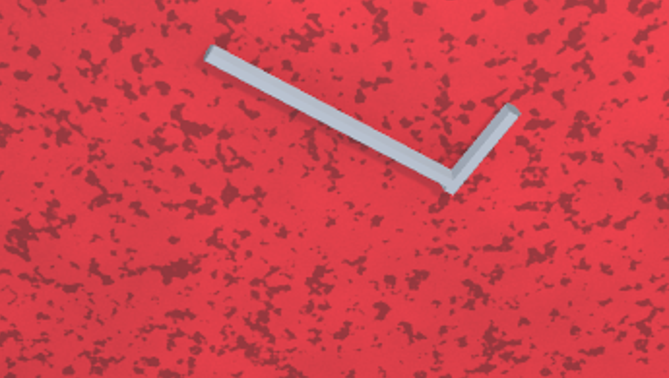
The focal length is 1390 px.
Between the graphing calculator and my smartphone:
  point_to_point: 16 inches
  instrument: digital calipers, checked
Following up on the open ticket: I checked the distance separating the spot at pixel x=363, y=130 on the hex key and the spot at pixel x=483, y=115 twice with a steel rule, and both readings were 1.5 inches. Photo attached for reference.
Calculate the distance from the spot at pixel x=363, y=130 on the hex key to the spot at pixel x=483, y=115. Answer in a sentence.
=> I get 1.5 inches.
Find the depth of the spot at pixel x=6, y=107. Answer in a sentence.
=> That's 16.9 inches.
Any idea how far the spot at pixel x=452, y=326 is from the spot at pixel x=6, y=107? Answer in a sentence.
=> It comes to 6.7 inches.
